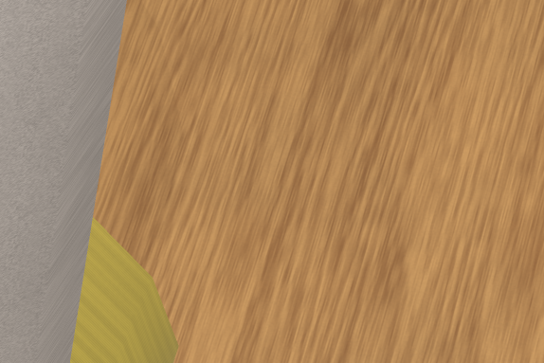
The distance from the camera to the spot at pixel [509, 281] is 93 cm.
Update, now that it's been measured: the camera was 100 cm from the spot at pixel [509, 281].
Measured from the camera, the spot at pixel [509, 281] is 100 cm away.
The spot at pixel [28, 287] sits 65.4 cm from the camera.
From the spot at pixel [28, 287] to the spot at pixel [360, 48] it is 42 cm.
